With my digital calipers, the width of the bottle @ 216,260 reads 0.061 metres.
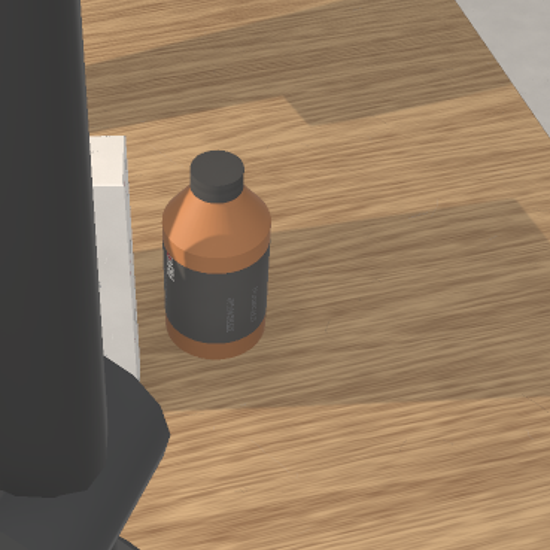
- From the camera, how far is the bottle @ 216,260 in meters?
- The depth is 0.677 metres.
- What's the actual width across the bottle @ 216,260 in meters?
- That's given as 0.061 metres.
